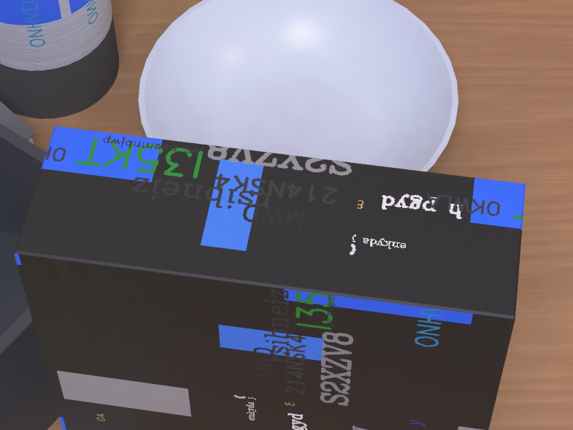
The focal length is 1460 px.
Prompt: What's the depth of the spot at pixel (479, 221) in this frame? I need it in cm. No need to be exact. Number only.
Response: 50

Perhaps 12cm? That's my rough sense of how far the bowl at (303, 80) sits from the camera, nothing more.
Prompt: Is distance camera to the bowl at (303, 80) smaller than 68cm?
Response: No

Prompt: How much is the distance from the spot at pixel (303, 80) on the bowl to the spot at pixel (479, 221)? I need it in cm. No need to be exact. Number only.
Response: 32

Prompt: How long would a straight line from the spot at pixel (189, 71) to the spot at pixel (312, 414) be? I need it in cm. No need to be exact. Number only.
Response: 29

